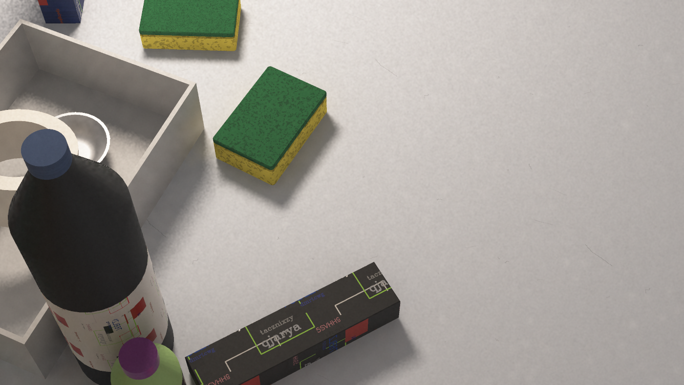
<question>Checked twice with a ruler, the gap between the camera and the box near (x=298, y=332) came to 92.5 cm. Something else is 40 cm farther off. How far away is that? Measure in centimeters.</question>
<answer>That comes to 132.5 cm.</answer>
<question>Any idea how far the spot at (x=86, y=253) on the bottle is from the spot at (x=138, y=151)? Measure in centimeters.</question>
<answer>34 cm</answer>
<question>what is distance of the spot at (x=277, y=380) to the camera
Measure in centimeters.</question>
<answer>93.5 cm from the camera.</answer>
